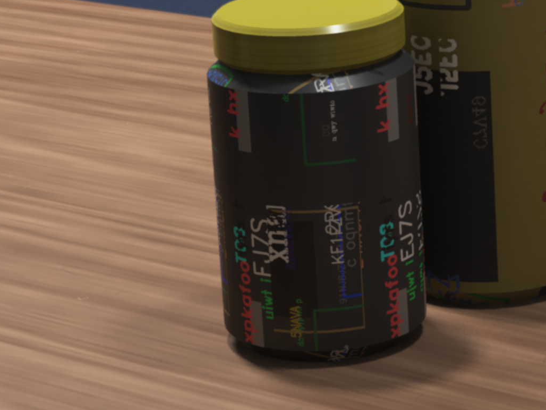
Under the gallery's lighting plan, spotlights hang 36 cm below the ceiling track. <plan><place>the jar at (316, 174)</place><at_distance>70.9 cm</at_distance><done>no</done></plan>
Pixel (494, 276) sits 92 cm from the camera.
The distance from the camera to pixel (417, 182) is 88.5 cm.
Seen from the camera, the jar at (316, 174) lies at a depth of 85.9 cm.
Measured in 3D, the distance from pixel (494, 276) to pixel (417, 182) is 5.4 cm.
